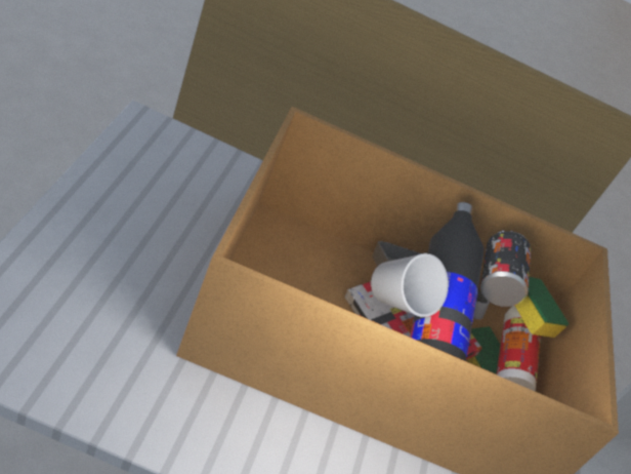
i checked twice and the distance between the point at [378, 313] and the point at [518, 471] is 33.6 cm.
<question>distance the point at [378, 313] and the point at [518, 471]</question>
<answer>33.6 cm</answer>
